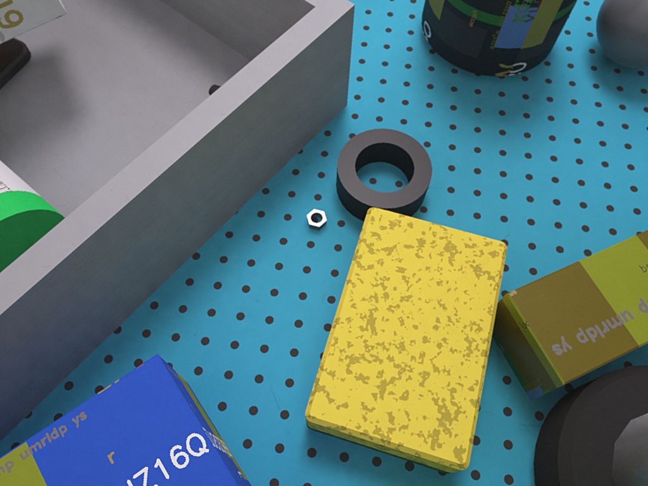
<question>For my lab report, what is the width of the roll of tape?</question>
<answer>Approximately 5.2cm.</answer>
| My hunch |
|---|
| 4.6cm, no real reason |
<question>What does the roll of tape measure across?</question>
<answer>About 5.2cm across.</answer>
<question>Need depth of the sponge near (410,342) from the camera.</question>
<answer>Its depth is about 24.2cm.</answer>
